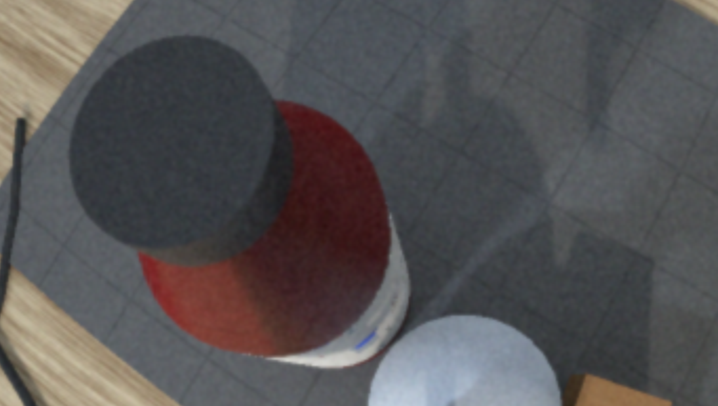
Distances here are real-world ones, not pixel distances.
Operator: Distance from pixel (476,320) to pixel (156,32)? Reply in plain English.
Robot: From pixel (156,32) to pixel (476,320) it is 17.7 cm.
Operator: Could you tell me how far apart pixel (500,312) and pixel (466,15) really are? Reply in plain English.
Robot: Measured in 3D, the distance from pixel (500,312) to pixel (466,15) is 11.5 cm.
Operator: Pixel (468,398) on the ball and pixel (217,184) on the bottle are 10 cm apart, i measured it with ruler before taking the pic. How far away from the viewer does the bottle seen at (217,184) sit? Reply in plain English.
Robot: Measured from the camera, the bottle seen at (217,184) is 8.1 cm away.
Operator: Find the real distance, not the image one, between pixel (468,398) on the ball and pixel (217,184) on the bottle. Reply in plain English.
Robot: Measured point to point, pixel (468,398) on the ball and pixel (217,184) on the bottle are 10 cm apart.
